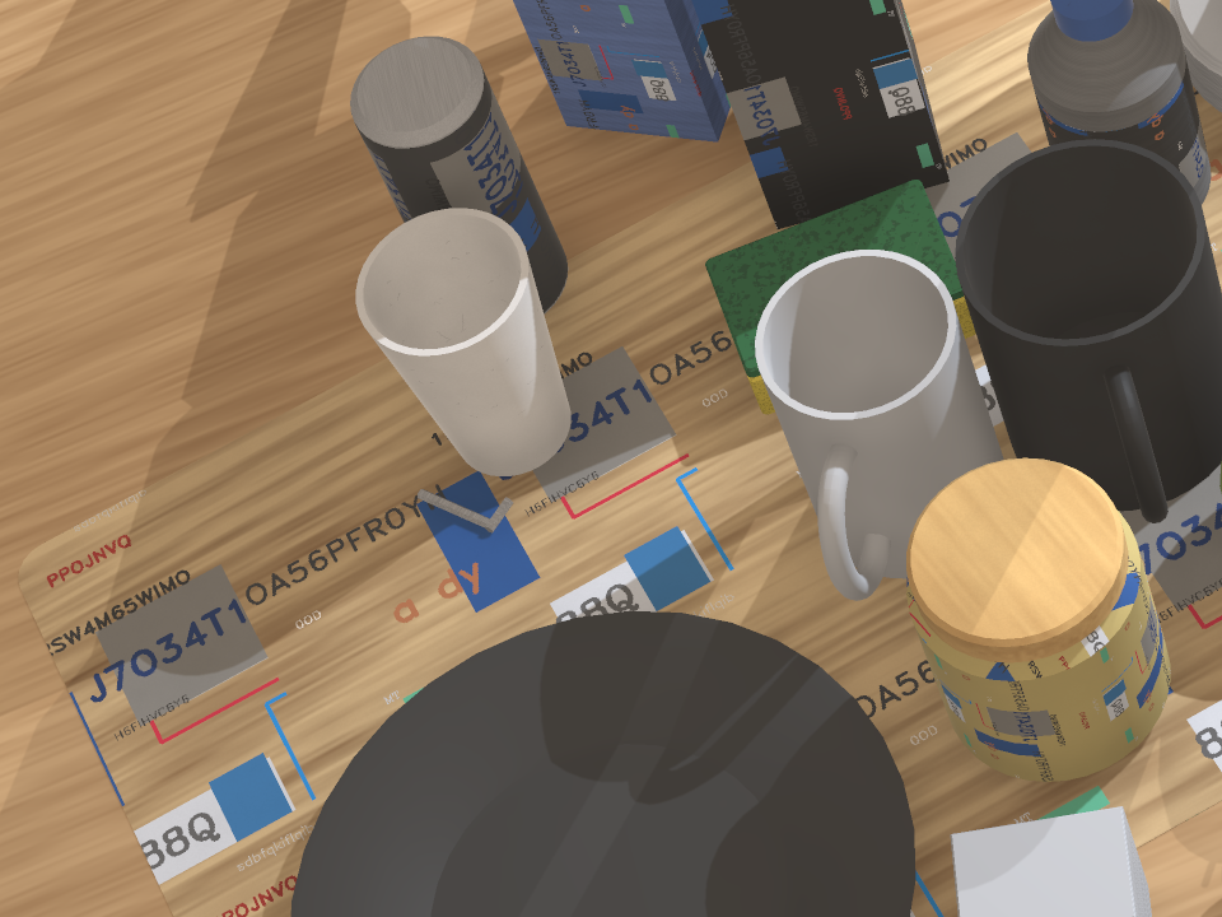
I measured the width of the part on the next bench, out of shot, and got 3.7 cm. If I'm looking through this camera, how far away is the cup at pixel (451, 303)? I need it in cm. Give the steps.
Actual span ≈ 6.1 cm
Edge pixels: (412, 389), (537, 295)
Span in the image = √((537 − 412)² + (389 − 295)²) = 156 px
Focal length ≈ 4270 px
Distance = focal length × actual span ÷ span in the image = 4270 × 6.1 ÷ 156 = 167.0 cm
